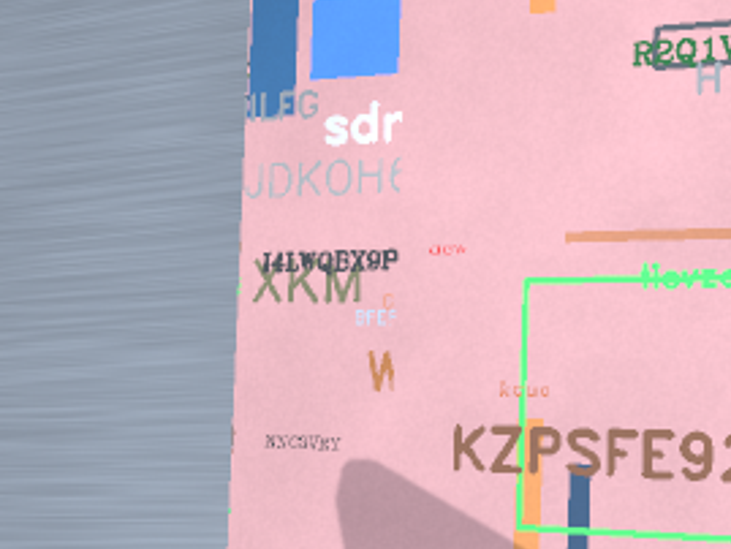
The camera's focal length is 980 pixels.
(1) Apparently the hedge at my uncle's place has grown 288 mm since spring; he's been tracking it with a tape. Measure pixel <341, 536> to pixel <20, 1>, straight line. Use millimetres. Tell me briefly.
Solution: 154 mm or so.
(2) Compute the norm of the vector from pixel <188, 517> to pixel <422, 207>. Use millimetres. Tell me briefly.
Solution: Roughly 90 mm.
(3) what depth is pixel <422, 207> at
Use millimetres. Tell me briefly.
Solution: Close to 160 mm.
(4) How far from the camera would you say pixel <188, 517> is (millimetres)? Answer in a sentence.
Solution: It's about 207 mm away.
